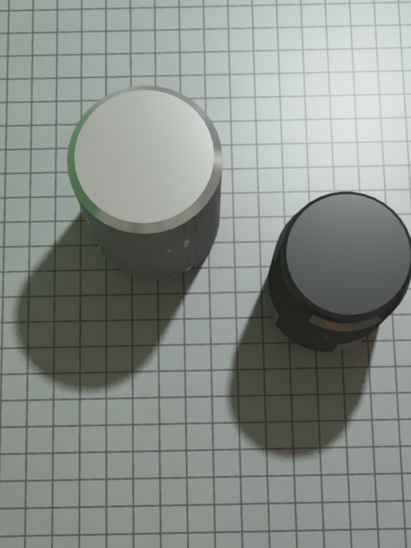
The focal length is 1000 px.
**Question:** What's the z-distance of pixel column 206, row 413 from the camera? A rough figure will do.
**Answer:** 56 cm

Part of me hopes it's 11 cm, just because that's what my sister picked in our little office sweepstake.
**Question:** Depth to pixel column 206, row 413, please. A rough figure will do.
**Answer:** 56 cm

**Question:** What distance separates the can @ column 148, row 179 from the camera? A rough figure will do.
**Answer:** 47 cm

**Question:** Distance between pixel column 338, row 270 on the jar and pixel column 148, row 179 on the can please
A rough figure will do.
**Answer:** 10 cm

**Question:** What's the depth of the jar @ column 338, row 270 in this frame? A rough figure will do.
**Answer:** 47 cm

